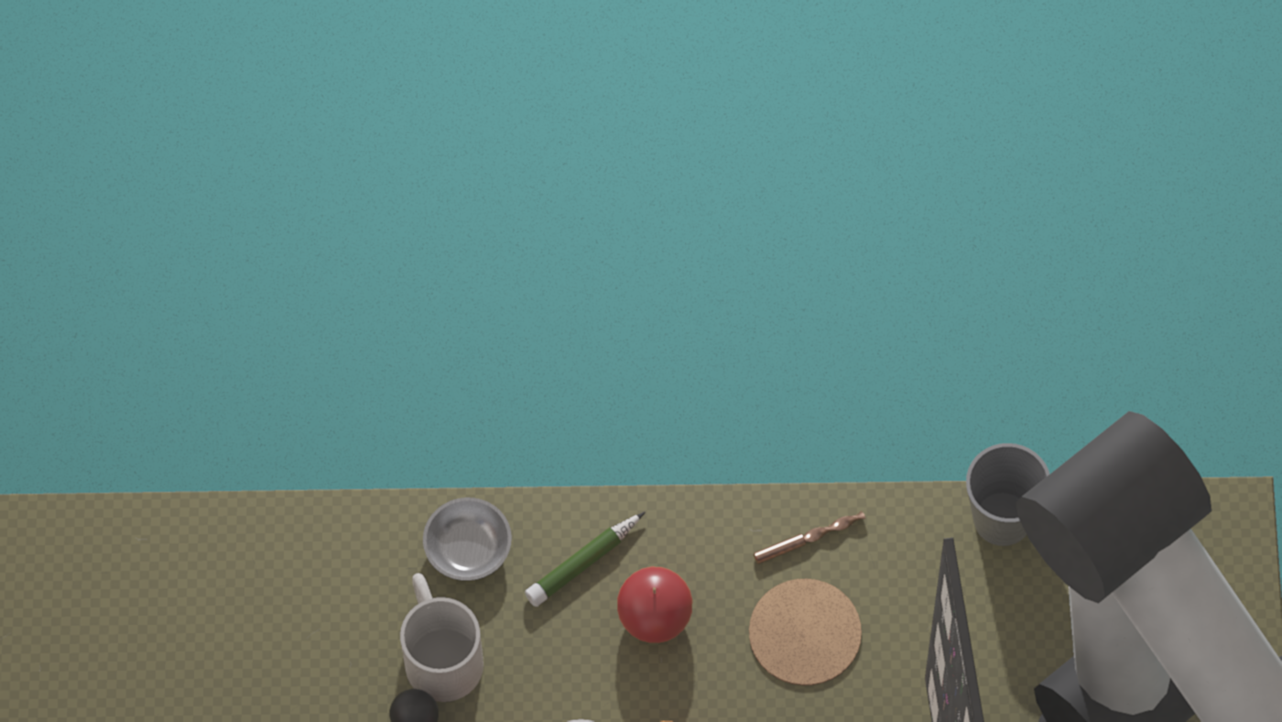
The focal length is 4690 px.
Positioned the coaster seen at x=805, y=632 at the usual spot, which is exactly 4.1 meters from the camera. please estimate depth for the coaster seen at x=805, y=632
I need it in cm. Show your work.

Distance = 410.0 cm, as given
There's nothing to calculate: the depth is 410.0 cm.
